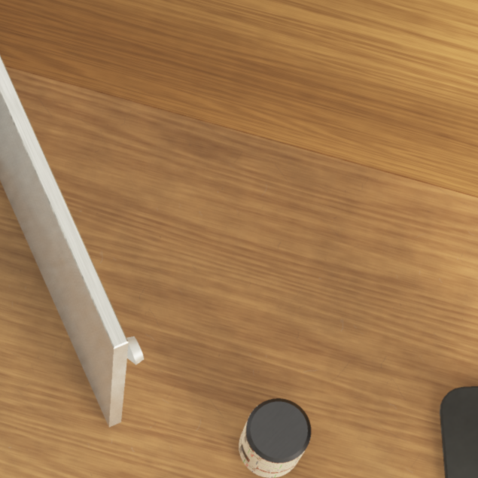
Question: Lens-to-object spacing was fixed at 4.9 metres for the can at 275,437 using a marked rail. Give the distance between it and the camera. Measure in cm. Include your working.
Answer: Distance = 490.0 cm (from the question)
So the depth is 490.0 cm.
